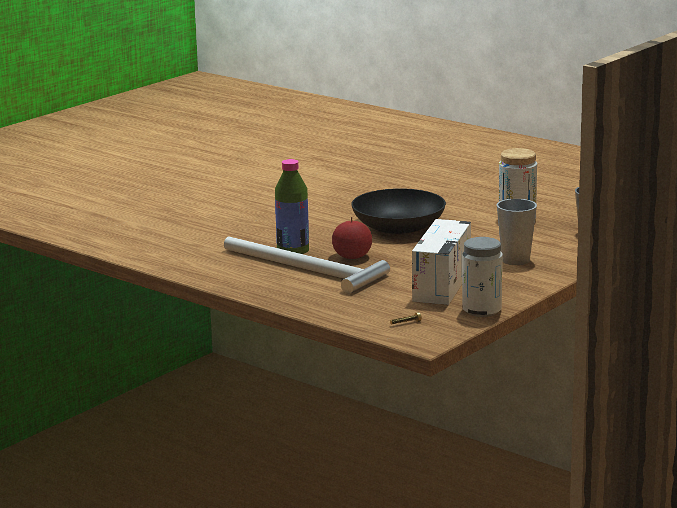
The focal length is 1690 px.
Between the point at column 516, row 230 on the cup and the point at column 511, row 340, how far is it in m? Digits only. 1
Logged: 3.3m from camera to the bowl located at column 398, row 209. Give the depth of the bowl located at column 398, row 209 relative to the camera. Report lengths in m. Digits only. 3.3
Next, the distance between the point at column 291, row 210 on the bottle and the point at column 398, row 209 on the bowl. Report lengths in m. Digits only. 0.3
